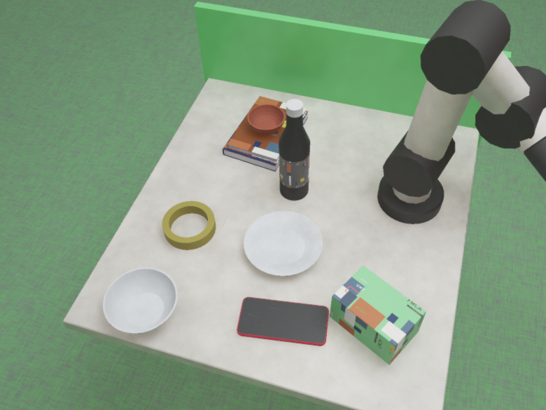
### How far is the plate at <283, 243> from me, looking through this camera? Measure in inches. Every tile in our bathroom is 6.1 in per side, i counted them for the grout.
~43 in

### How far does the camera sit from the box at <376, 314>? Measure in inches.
~36.1 in

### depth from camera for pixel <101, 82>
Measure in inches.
~92.8 in

